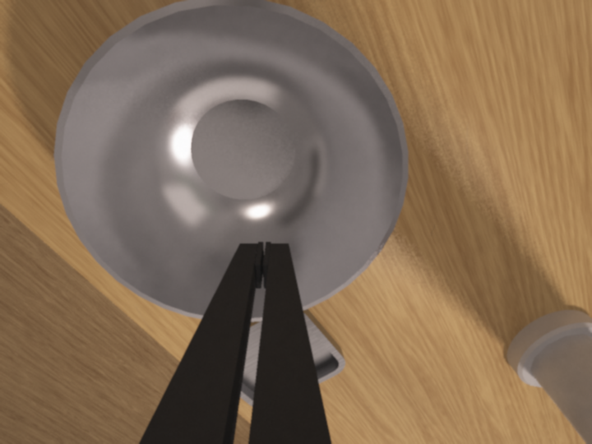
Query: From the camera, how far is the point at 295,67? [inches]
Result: 7.8 inches, roughly.
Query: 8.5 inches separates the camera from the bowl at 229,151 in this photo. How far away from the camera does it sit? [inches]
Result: 8.5 inches, as you mentioned.
